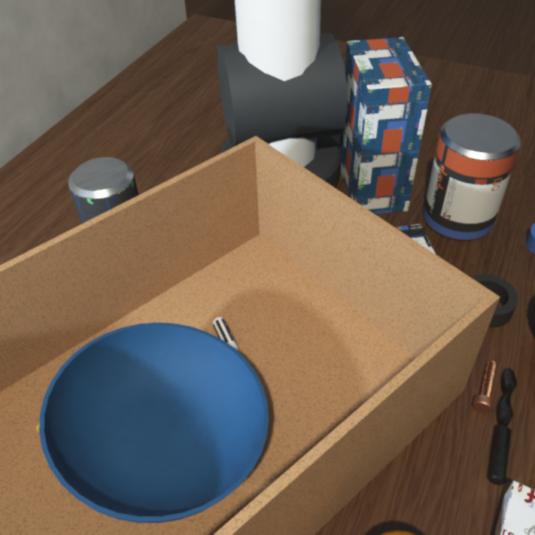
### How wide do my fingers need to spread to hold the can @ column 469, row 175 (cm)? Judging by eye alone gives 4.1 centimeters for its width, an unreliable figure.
7.1 centimeters

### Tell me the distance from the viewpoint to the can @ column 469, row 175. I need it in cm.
55.2 centimeters

